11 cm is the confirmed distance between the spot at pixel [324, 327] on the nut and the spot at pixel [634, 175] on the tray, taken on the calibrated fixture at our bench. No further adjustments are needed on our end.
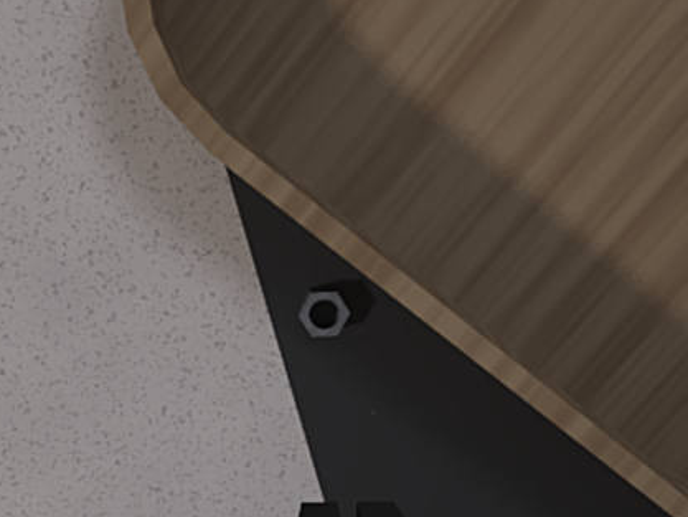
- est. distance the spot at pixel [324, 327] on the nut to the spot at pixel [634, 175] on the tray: 11 cm
